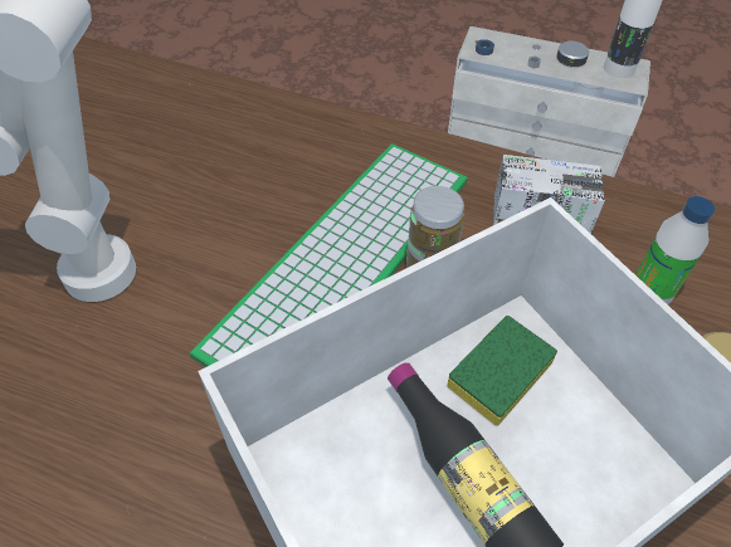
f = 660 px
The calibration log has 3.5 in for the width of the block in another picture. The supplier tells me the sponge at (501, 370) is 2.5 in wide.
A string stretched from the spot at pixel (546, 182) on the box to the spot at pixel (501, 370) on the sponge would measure 8.8 in.
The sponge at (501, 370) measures 2.5 in across.
